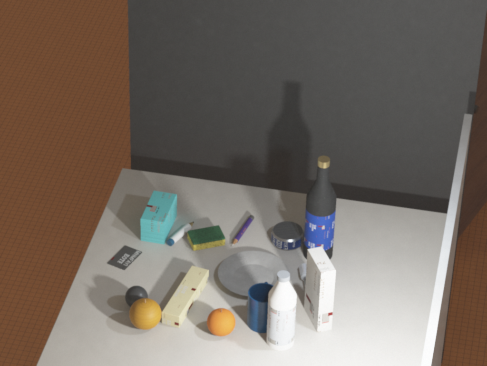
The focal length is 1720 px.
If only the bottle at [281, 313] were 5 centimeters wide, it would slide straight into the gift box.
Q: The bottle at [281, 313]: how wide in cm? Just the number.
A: 7
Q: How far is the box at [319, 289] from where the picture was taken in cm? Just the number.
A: 410
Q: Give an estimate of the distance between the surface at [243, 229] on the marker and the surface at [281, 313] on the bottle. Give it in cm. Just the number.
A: 47
